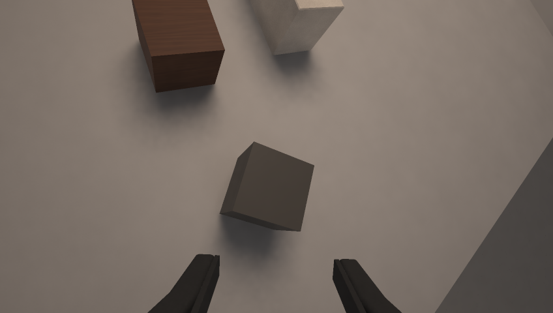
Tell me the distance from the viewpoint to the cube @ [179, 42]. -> 6.2 inches
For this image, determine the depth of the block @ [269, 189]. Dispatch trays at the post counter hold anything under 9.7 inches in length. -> 6.2 inches
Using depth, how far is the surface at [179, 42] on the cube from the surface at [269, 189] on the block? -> 4.3 inches
